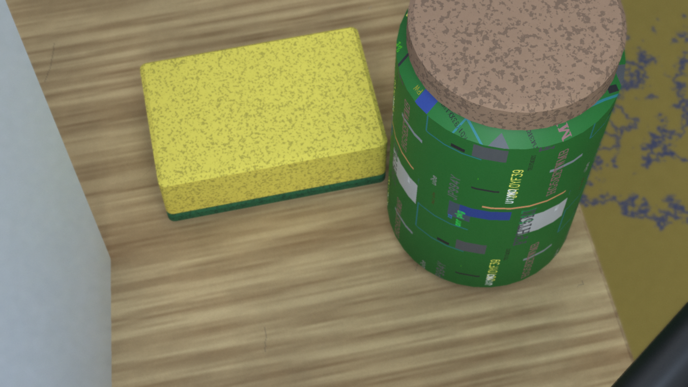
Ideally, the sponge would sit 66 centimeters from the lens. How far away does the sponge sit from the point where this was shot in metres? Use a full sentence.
The distance between the lens and the sponge is 0.512 m.

